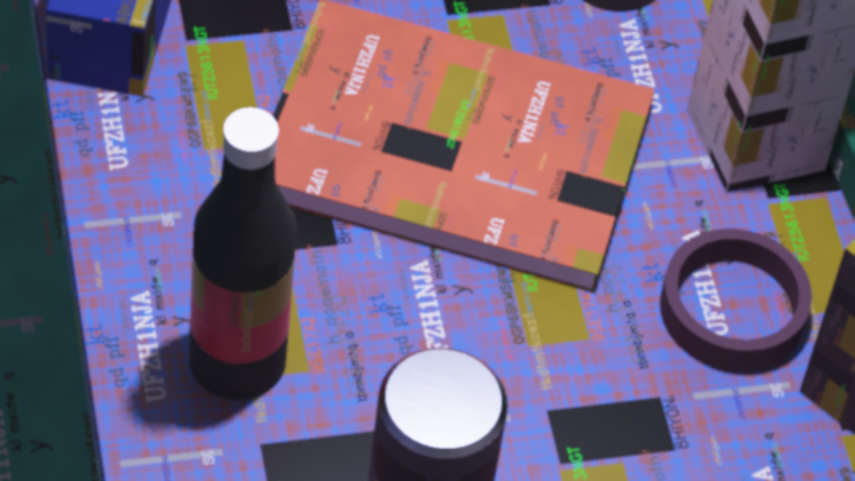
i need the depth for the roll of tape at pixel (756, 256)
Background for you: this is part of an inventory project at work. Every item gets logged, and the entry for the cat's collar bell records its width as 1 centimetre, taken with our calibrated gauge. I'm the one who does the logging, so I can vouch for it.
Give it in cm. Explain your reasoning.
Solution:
Actual size ~ 9.0 cm
Opposite edges: (665, 279), (805, 320)
Size in pixels = sqrt((805 - 665)**2 + (320 - 279)**2) = 146 px
Focal length ~ 3090 px
Distance from the camera = focal length * actual size / size in pixels = 3090 * 9.0 / 146 = 190.5 cm
